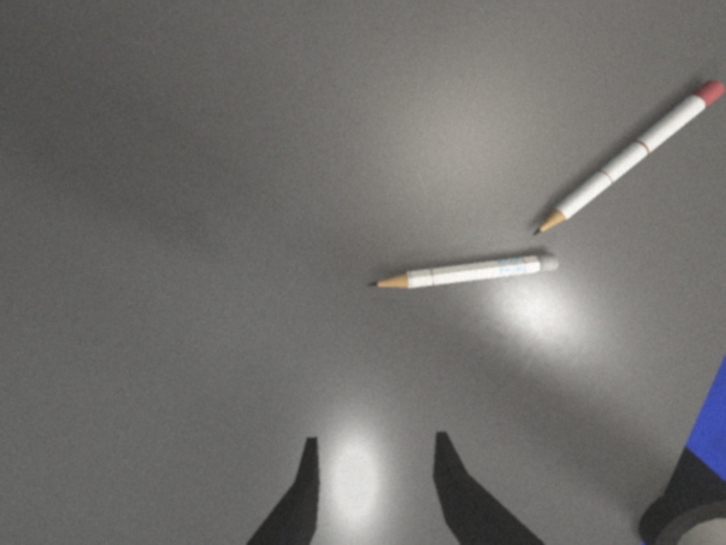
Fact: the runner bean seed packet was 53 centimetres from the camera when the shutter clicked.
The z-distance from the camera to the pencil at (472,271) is 21 centimetres.
